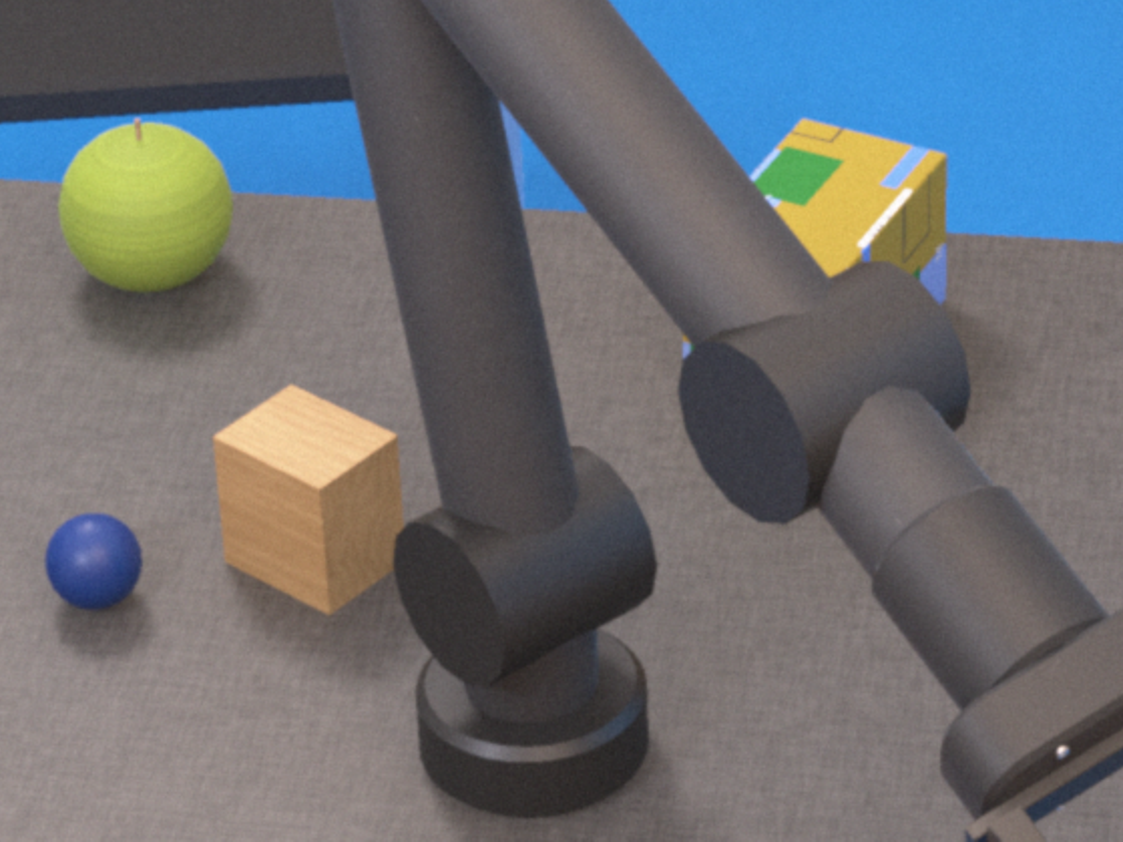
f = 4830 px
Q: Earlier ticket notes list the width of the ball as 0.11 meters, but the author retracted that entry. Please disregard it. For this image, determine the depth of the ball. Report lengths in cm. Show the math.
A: True span ≈ 3.8 cm
Endpoints: (51, 539), (135, 582)
Apparent span = √((135 − 51)² + (582 − 539)²) = 94 px
Distance = focal length × true span ÷ apparent span = 4830 × 3.8 ÷ 94 = 195.3 cm
